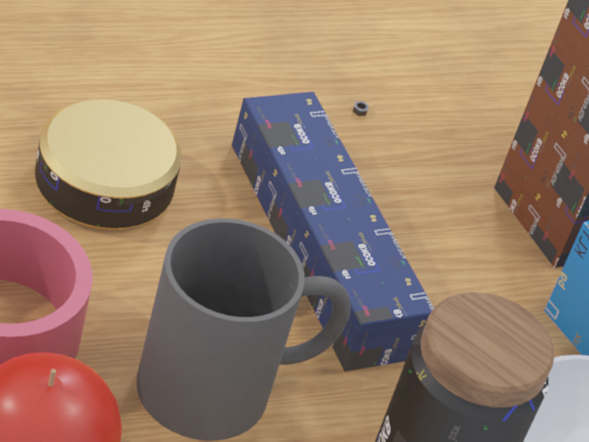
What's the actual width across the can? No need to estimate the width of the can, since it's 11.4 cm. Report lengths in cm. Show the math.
True size = 11.4 cm, as given
No estimate is needed, so the answer is 11.4 cm.
